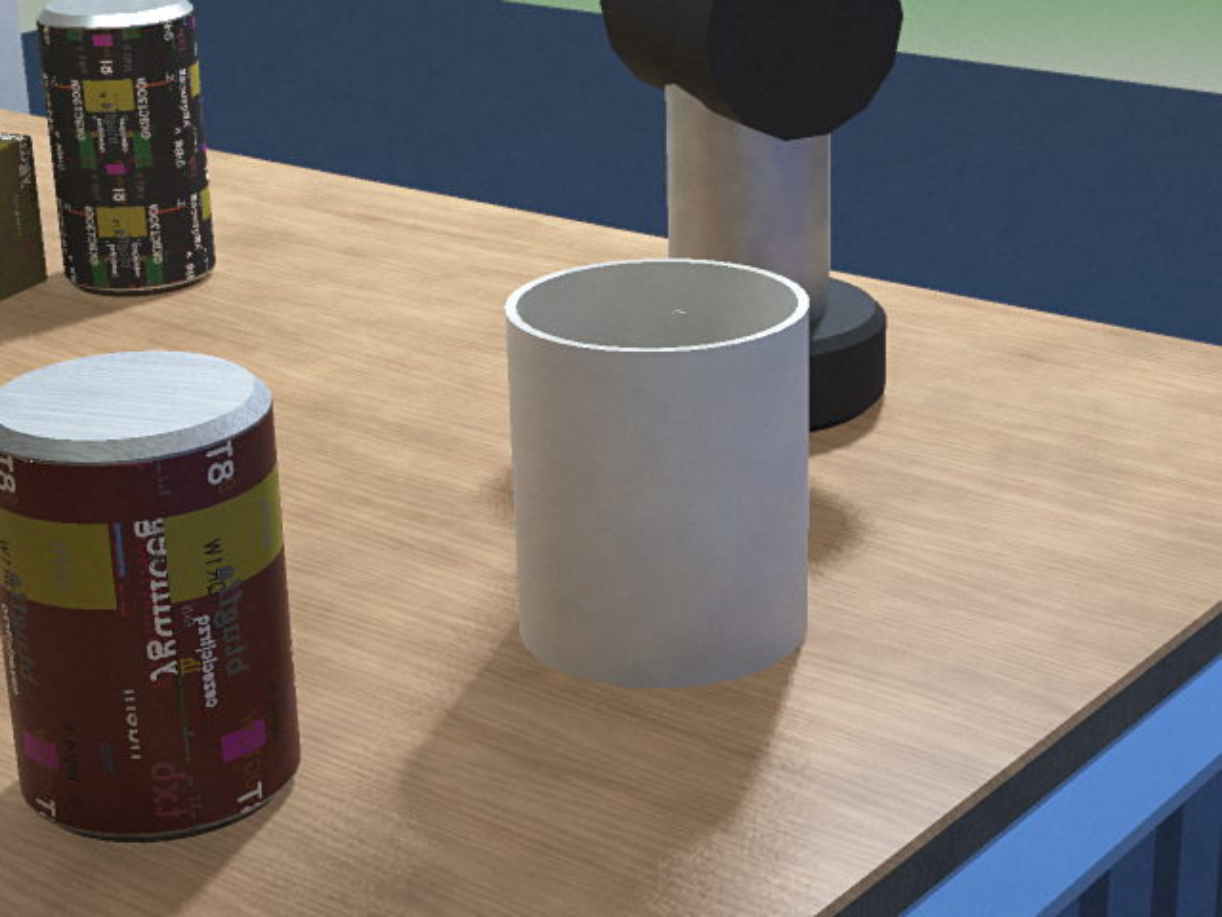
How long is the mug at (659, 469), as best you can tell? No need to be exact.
around 0.13 m
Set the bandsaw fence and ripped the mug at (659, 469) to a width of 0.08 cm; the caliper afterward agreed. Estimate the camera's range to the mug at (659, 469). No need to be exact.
around 0.68 m
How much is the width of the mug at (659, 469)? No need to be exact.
That 0.08 cm doesn't fit this picture. I'd estimate 0.08 m.
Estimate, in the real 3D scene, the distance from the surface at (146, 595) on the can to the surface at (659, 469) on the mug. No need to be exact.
around 0.15 m
